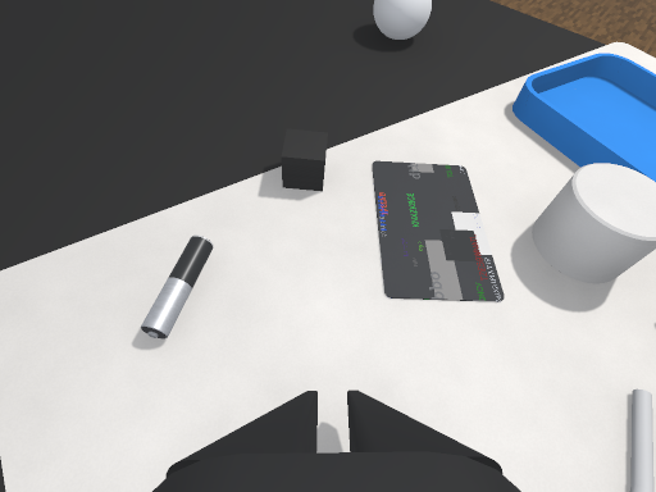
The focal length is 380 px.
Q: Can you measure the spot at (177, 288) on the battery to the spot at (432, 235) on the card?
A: around 118 mm
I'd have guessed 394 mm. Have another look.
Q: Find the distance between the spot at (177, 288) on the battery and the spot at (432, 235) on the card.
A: around 118 mm
